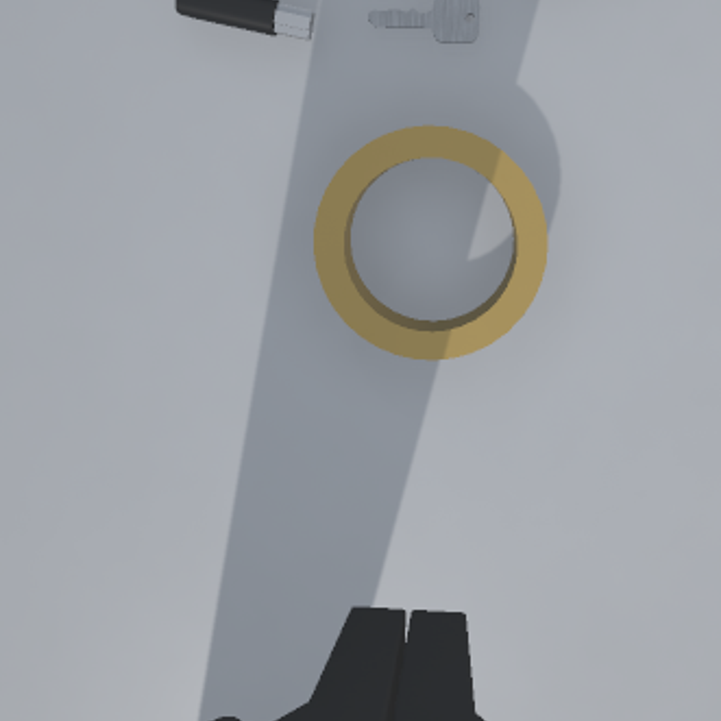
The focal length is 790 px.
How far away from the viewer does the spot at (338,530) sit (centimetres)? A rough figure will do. 41 cm.
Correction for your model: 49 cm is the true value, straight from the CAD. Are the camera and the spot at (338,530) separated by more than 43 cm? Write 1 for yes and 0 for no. 1
